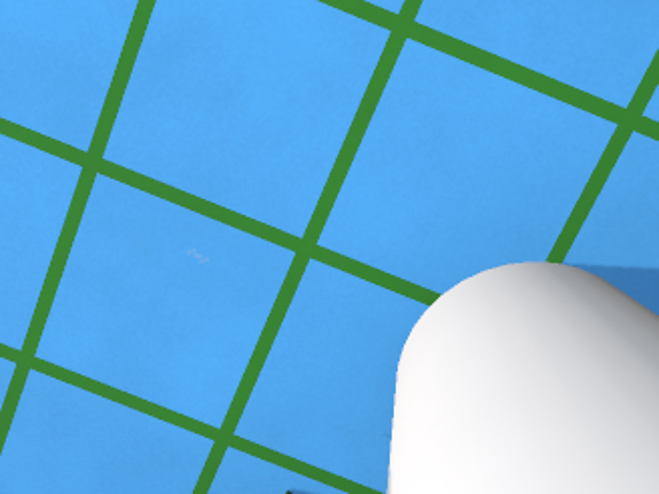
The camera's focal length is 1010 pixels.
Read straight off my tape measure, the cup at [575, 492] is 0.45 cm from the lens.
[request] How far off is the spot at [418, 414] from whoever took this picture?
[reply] 15.2 cm.
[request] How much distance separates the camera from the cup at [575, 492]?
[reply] 0.45 cm can't be right. It looks like about 9.9 cm.
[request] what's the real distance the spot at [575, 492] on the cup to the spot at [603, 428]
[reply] 1.4 cm.
